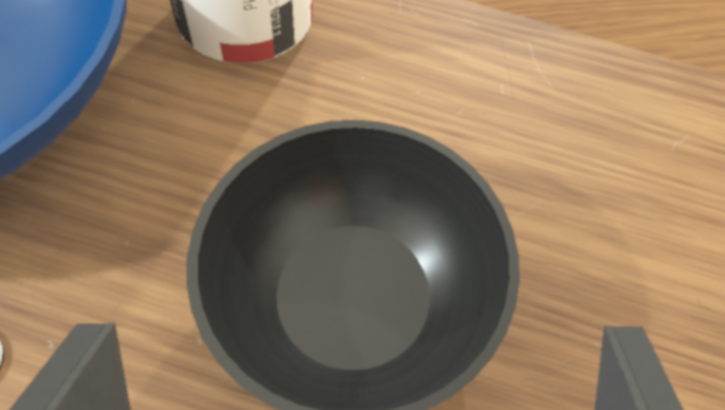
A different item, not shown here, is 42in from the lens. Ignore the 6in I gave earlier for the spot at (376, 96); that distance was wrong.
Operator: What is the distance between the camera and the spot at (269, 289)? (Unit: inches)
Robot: The camera is 9in from the spot at (269, 289).
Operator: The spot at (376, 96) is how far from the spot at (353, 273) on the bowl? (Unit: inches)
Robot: Roughly 3in.
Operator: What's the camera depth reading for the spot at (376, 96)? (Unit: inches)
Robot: The camera is 11in from the spot at (376, 96).
